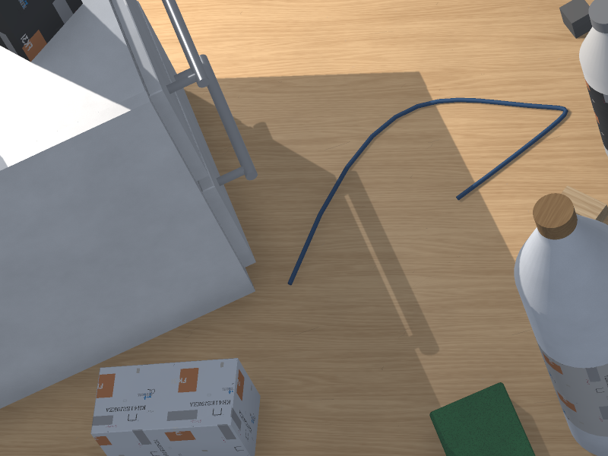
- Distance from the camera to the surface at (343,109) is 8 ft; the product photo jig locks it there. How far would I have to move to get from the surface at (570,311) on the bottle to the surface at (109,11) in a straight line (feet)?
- 2 ft
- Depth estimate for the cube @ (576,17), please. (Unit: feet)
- It's 8 ft away.
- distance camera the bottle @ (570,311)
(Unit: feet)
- 6 ft.
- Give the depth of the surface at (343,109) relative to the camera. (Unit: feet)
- 8 ft, going by the figure you gave.
